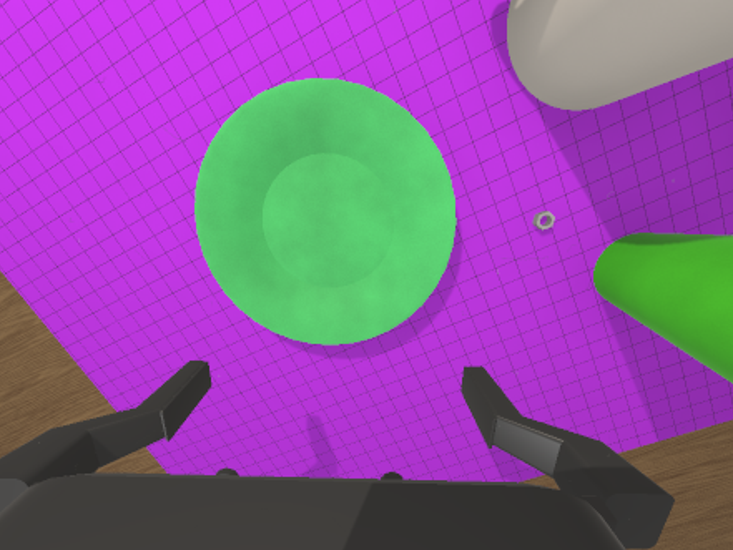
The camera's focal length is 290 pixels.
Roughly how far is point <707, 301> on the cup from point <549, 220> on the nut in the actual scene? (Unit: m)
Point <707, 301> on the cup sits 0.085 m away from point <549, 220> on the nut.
0.085 m
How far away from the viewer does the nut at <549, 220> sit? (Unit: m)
around 0.196 m
